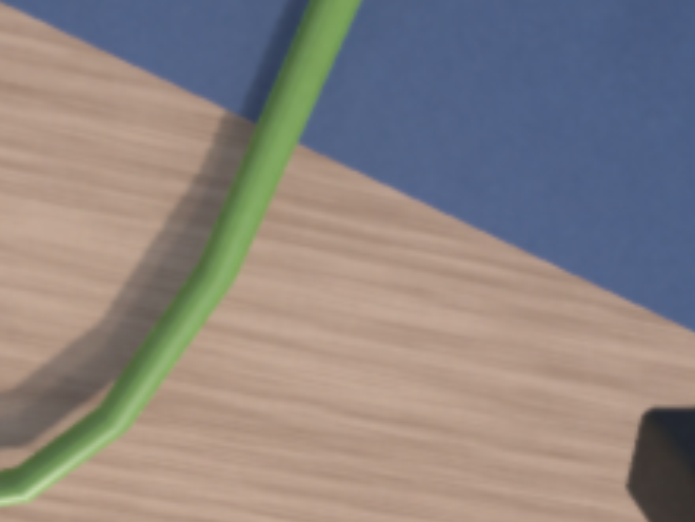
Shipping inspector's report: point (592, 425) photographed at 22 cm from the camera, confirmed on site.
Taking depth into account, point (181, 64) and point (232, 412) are 7.2 cm apart.
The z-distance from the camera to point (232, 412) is 20.4 cm.
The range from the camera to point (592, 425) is 22 cm.
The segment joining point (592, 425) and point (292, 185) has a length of 8.3 cm.
